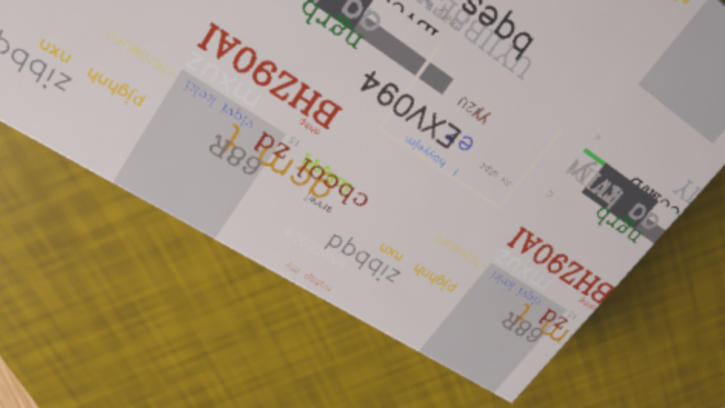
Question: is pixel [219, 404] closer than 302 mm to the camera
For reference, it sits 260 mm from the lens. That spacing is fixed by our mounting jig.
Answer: Yes.

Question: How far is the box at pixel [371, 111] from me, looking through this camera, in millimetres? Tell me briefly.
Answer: Depth: 194 mm.

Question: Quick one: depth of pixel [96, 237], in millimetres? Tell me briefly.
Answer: The depth is 233 mm.

